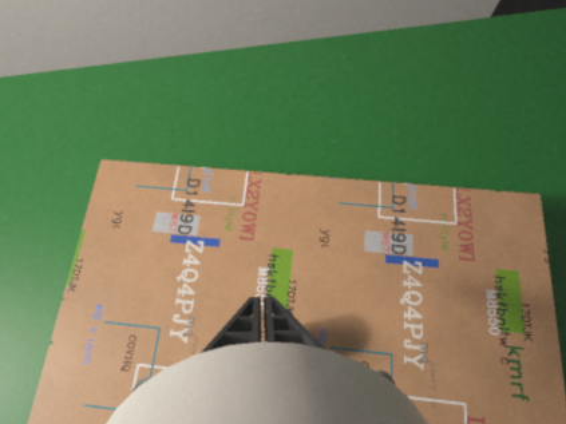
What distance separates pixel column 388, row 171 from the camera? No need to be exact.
approximately 27 centimeters
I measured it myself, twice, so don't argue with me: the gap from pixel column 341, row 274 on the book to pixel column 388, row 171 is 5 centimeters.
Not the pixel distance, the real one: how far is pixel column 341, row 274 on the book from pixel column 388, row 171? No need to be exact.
5 centimeters
